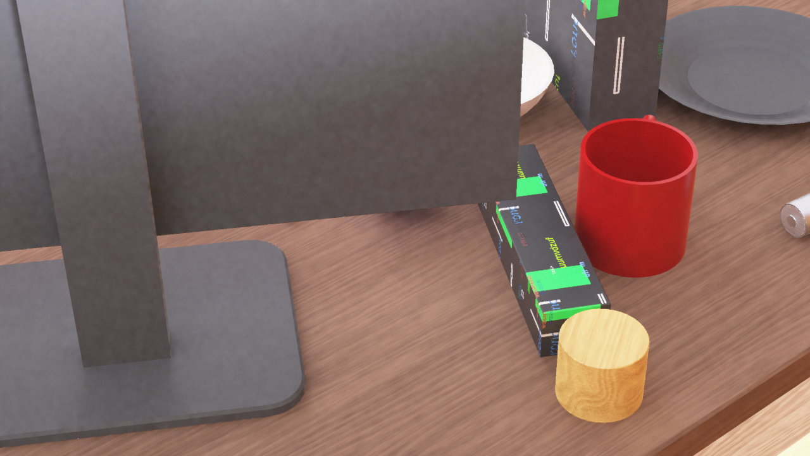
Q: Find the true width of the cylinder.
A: I'd put it at 54 mm.
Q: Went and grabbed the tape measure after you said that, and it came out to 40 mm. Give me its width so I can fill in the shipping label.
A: 40 mm, as you mentioned.
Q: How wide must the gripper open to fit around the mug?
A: 57 mm
